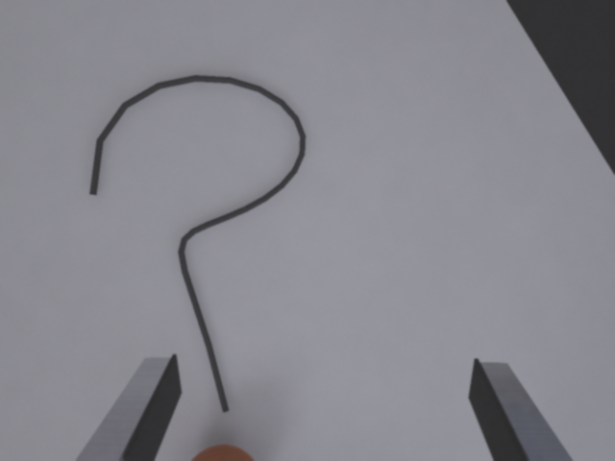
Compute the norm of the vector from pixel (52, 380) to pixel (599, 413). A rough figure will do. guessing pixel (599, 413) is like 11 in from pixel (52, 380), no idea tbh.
13 in
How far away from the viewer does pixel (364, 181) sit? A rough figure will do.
11 in
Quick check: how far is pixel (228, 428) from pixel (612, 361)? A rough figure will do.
10 in
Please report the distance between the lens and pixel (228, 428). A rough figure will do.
10 in
